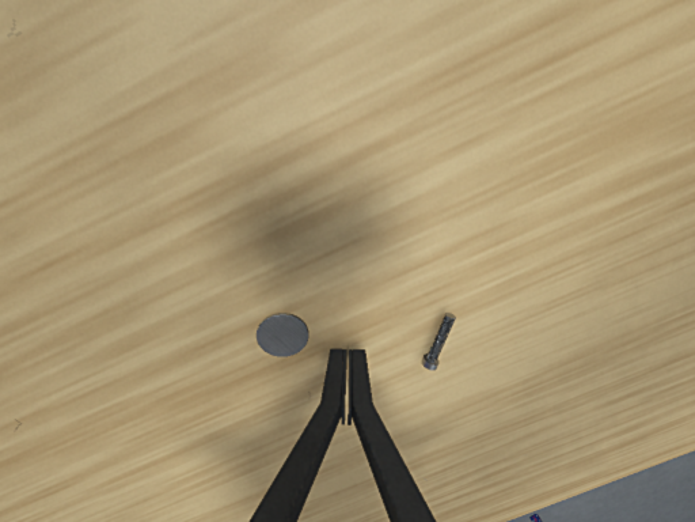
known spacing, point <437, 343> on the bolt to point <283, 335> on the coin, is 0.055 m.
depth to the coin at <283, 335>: 0.097 m
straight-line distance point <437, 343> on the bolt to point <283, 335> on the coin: 0.055 m
